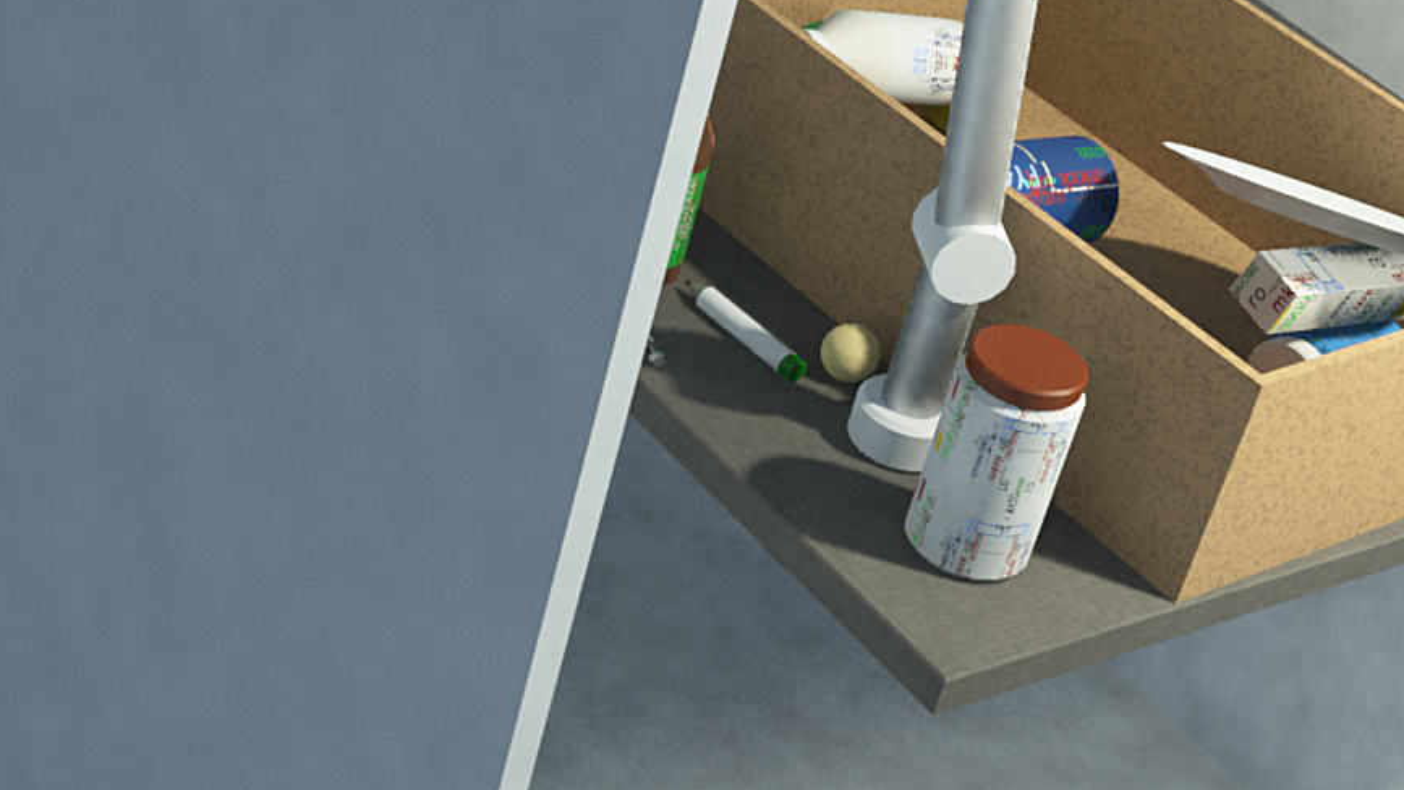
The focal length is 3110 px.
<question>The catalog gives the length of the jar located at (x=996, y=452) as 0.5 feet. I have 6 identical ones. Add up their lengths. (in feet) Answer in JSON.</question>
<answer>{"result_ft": 3}</answer>
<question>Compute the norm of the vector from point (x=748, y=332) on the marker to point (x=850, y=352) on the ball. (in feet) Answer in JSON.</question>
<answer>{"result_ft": 0.2}</answer>
